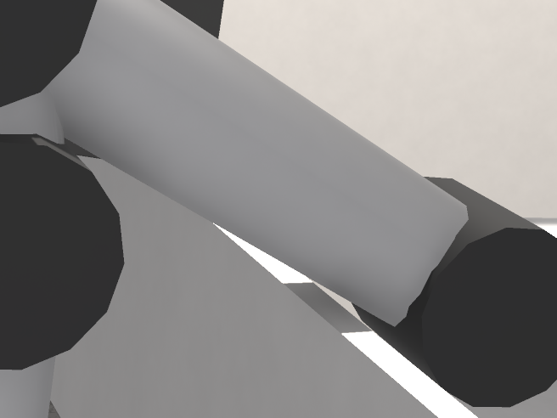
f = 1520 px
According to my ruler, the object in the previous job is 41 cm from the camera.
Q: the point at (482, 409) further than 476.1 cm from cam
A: No.
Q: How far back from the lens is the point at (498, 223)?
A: 80.1 cm.
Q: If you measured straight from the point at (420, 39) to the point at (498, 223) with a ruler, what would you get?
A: 341.9 cm.
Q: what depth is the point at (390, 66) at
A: 418 cm.
